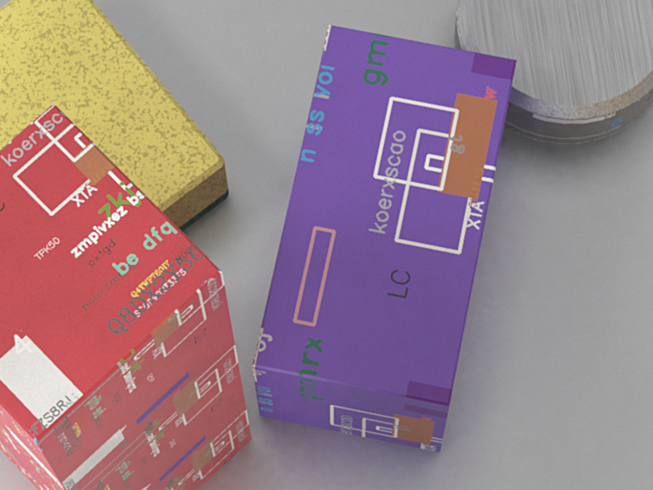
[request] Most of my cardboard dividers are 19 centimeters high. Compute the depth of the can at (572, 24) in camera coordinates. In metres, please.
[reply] Approx. 0.833 m.
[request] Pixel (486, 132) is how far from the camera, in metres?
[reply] Approx. 0.778 m.
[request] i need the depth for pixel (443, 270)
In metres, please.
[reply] Approx. 0.762 m.
